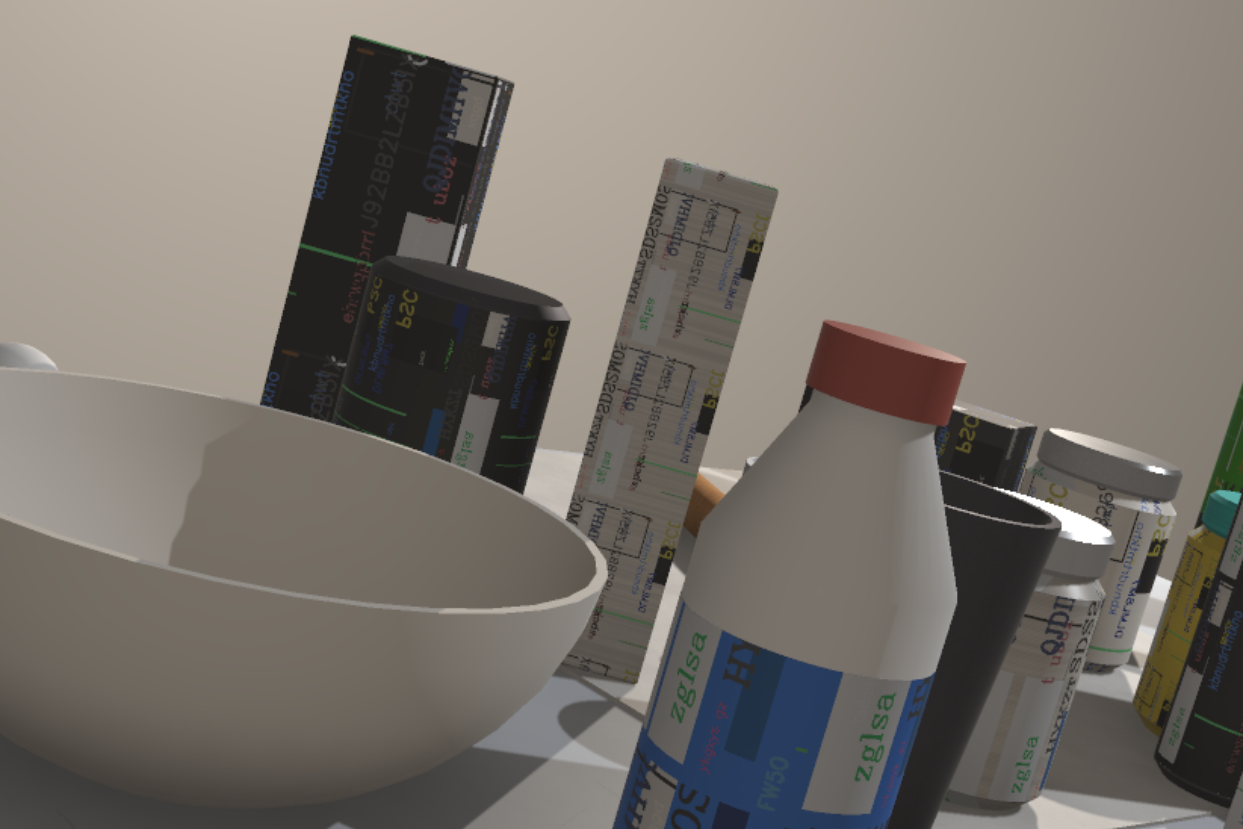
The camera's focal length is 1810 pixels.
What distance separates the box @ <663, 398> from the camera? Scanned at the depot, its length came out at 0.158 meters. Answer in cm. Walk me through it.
Physical size ≈ 15.8 cm (from the question)
Opposite edges: (581, 669), (723, 172)
Size in the image = √((723 − 581)² + (669 − 172)²) = 517 px
Depth = focal length × physical size ÷ size in the image = 1810 × 15.8 ÷ 517 = 55.3 cm
